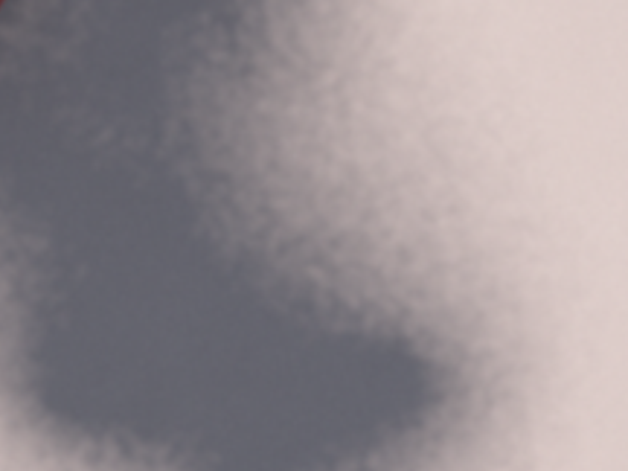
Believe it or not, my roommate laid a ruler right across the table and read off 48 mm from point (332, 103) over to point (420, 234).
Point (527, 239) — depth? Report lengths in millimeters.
Depth: 315 mm.

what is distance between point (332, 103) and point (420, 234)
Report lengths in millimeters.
It's 48 mm, as stated.

